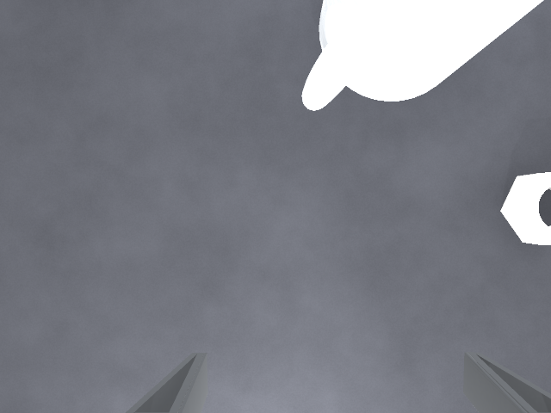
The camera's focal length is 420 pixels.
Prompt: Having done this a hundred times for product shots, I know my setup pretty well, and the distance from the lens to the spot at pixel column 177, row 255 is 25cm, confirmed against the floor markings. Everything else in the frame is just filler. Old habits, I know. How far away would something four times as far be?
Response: 100cm.

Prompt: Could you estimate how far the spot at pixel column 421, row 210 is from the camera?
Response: 24.8cm.

